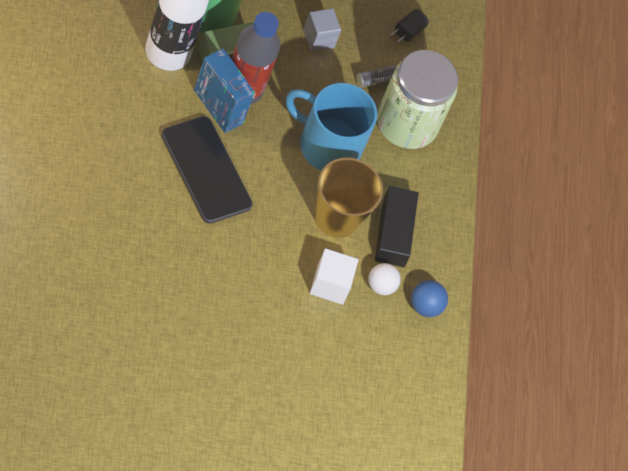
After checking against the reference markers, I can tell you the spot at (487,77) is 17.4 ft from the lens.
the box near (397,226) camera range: 13.5 ft
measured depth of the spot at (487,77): 17.4 ft
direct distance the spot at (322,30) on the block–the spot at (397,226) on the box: 1 ft
